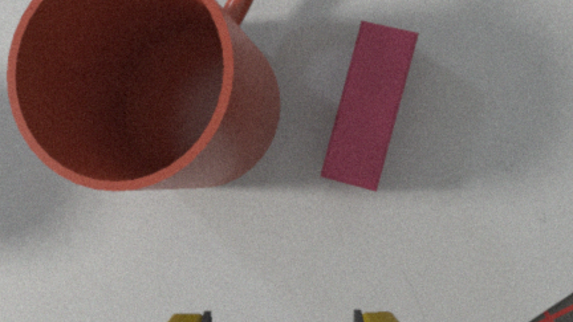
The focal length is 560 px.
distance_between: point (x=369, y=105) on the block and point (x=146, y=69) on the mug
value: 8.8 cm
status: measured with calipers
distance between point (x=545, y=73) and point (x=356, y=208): 8.1 cm
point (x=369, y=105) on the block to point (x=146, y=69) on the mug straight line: 8.8 cm
